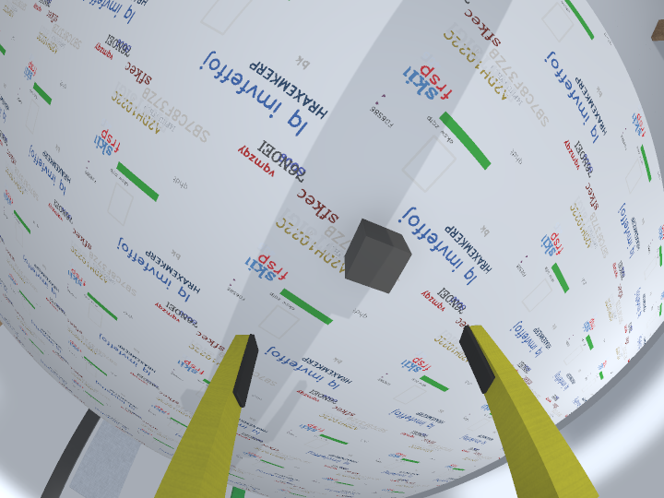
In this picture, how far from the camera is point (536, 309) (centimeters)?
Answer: 25
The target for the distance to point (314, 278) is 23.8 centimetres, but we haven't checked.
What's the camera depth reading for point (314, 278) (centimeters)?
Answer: 23.6
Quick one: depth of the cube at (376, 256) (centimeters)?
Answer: 18.6
